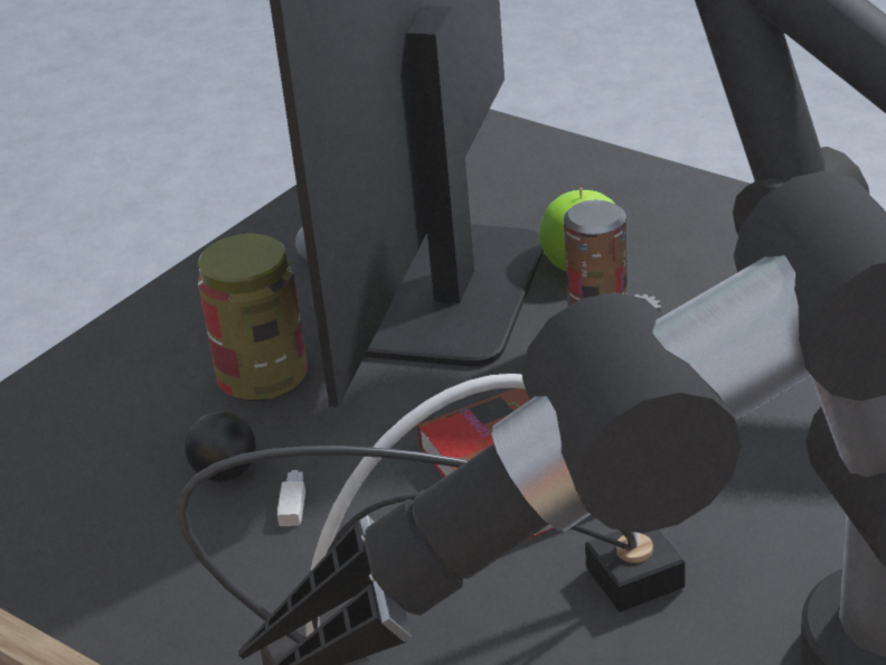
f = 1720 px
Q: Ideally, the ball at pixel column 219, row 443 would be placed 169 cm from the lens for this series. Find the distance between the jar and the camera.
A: 143 cm
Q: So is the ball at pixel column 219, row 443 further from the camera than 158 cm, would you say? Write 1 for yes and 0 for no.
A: 0
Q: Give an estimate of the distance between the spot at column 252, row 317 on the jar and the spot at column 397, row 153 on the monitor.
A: 18 cm
